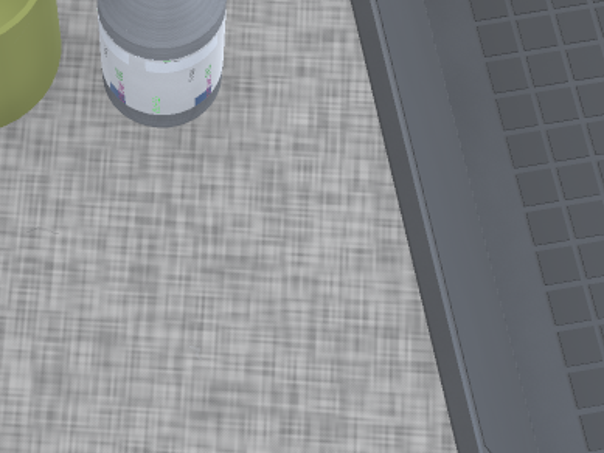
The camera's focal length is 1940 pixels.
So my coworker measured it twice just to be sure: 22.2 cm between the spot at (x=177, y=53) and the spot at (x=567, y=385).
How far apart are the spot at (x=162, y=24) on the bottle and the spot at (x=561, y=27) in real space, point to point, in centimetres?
~20.7 cm
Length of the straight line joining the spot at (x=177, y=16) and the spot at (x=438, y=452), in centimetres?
~22.1 cm
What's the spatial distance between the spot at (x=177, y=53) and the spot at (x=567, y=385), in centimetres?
22.2 cm
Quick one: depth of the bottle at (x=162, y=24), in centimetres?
~81.5 cm
